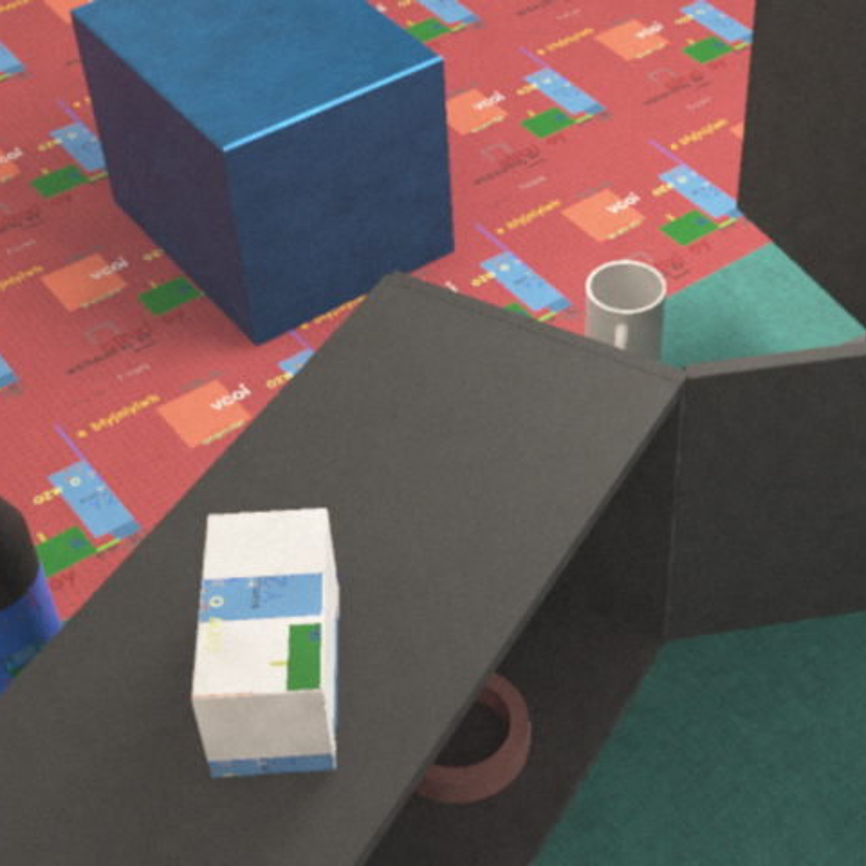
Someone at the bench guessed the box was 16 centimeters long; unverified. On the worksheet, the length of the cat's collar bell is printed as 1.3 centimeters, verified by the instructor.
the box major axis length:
14 centimeters.
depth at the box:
87 centimeters.
